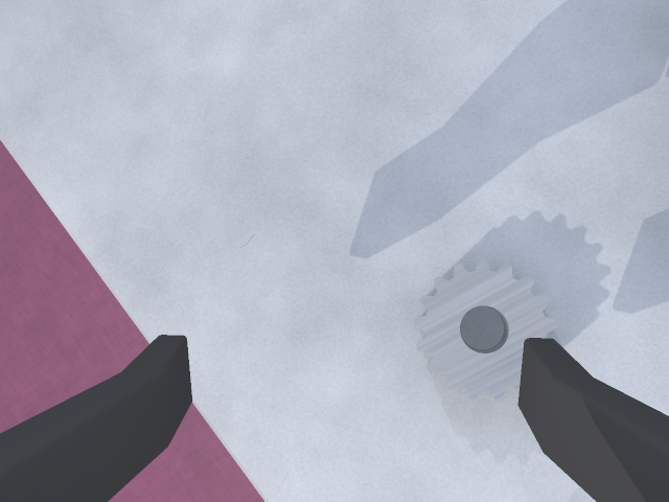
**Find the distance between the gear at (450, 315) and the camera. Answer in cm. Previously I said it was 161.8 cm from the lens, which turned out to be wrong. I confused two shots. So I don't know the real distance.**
about 15.7 cm

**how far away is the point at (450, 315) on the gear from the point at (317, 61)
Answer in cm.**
about 9.8 cm

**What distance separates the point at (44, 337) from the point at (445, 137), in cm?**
about 130.7 cm

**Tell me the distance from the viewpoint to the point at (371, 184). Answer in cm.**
about 18.2 cm

